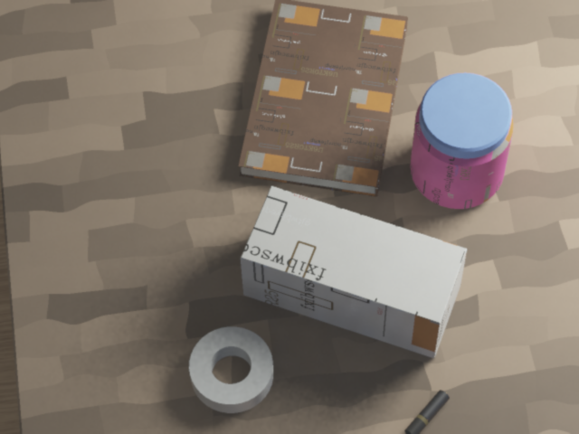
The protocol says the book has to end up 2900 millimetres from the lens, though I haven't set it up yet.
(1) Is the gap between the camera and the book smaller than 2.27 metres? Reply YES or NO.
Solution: YES.
